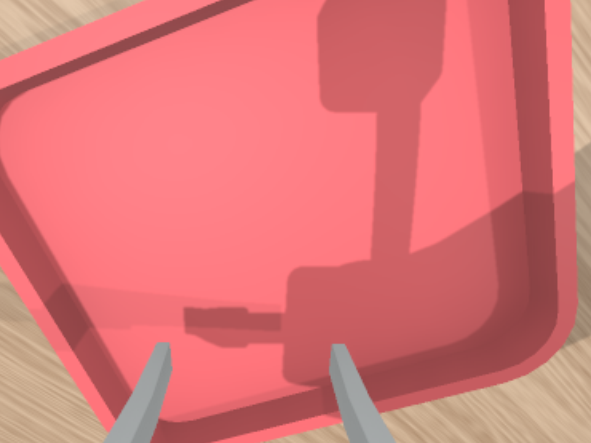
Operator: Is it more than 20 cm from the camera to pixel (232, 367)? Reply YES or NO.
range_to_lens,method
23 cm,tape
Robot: YES
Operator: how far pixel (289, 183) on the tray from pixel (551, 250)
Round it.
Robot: 13 cm
